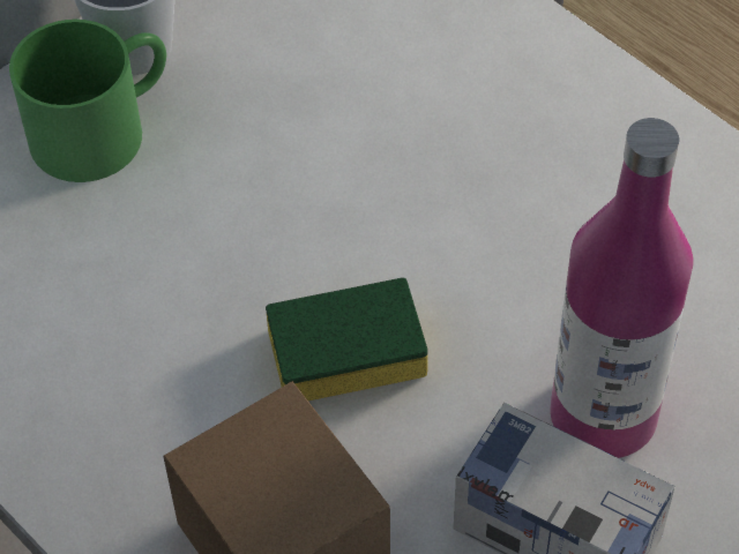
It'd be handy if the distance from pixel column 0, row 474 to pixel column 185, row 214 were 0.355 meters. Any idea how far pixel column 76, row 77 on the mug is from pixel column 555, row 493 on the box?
Roughly 0.535 meters.
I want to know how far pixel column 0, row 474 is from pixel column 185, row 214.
Somewhere around 0.253 meters.
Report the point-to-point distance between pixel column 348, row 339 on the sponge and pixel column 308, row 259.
It's about 0.105 meters.
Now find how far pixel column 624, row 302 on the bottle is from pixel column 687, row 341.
Close to 0.223 meters.
